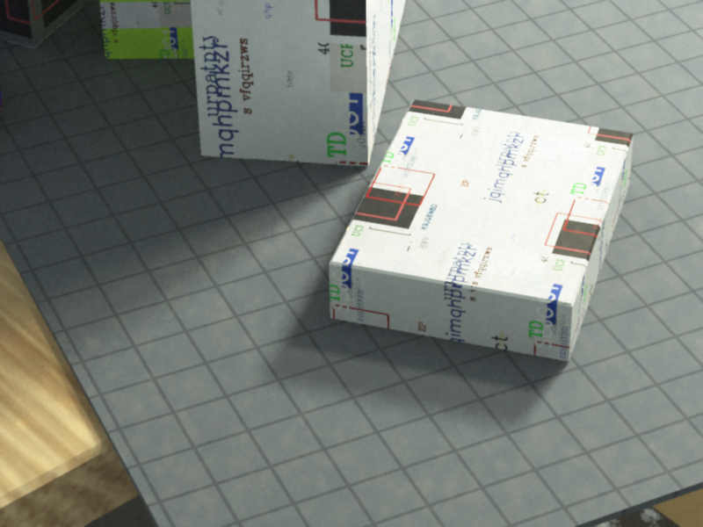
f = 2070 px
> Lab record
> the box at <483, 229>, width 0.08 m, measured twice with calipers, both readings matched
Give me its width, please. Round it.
0.08 m.
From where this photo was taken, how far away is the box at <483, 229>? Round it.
0.65 m.
